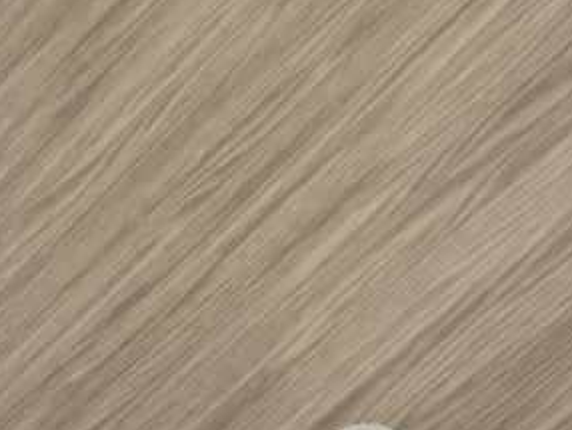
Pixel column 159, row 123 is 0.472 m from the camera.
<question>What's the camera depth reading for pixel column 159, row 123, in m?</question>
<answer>0.472 meters</answer>
